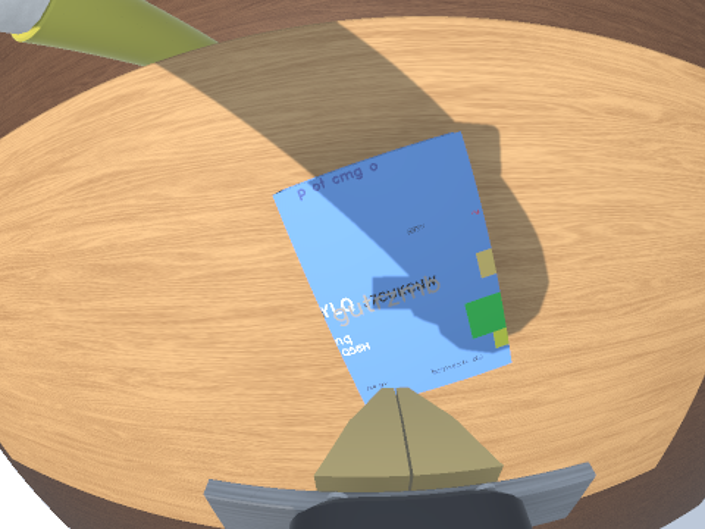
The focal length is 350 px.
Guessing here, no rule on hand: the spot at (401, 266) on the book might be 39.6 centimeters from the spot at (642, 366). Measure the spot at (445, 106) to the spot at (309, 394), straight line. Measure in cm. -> 26.7
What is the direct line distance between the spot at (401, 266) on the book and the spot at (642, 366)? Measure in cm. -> 32.7
